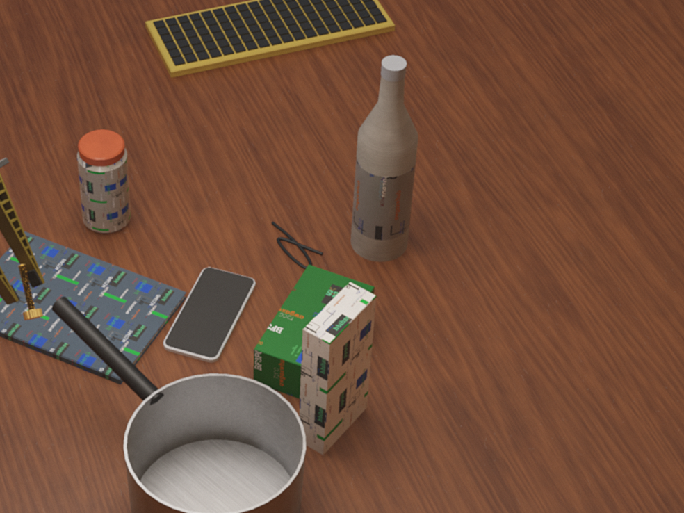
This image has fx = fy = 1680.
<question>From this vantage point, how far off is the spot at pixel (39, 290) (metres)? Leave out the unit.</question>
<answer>2.14</answer>
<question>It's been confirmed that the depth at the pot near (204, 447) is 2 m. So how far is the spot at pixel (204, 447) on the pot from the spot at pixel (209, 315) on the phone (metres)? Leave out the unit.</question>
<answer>0.21</answer>
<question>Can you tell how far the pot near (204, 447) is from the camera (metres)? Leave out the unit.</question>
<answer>2</answer>
